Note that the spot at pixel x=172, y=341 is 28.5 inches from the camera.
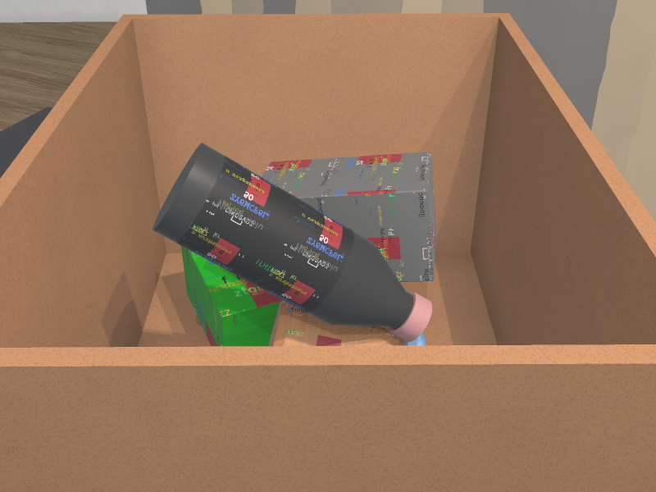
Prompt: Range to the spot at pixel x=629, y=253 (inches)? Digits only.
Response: 16

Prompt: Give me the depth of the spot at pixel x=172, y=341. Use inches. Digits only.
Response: 28.5

